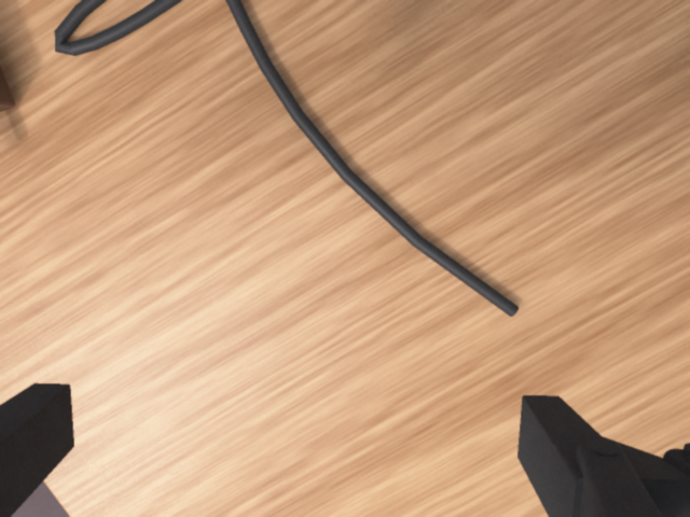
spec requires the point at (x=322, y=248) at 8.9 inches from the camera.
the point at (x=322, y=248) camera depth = 9.7 inches
